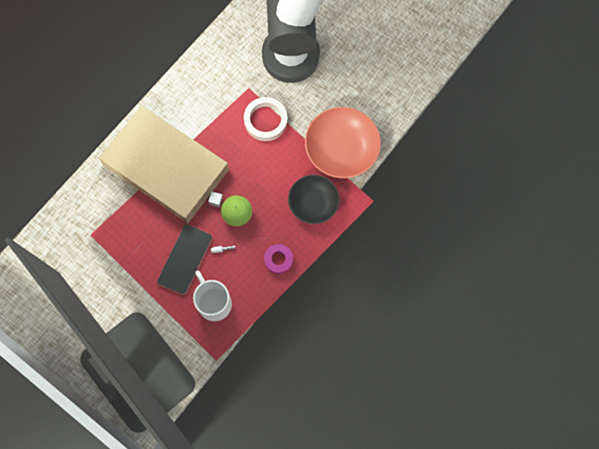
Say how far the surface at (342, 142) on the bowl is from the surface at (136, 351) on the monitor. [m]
0.67
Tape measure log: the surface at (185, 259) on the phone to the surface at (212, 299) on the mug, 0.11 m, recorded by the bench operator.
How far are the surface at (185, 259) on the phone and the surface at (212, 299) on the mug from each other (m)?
0.11
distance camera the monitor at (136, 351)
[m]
1.69
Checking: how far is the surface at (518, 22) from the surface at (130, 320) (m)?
1.73
